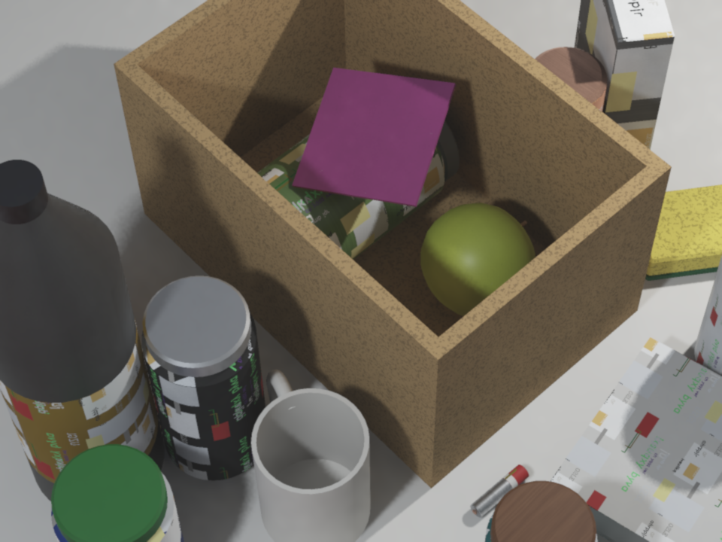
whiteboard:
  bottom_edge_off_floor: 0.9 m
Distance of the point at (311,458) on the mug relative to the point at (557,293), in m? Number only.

0.2

